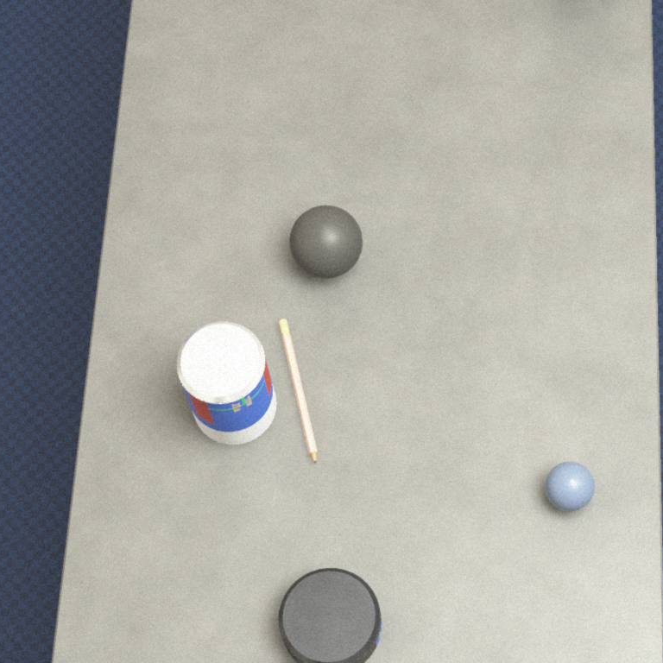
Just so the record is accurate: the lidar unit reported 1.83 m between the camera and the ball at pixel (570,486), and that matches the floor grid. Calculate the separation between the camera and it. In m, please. 1.83 m.
